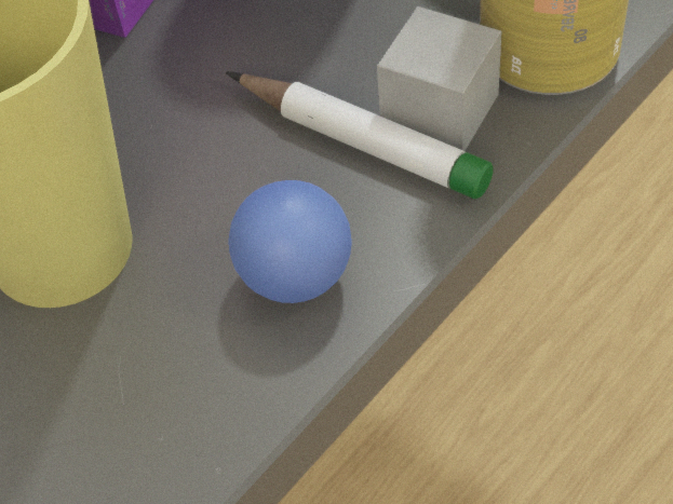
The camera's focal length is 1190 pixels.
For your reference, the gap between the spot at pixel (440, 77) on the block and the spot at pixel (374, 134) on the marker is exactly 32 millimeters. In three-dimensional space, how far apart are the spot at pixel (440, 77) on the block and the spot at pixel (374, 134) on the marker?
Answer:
32 millimeters.
